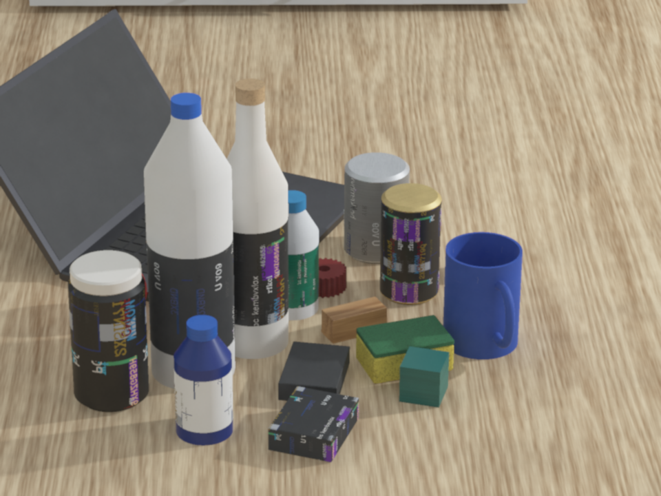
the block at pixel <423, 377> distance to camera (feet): 7.4
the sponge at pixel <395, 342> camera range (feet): 7.6
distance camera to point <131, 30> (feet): 10.3
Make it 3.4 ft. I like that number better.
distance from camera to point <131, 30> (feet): 10.3
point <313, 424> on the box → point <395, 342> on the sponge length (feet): 0.5
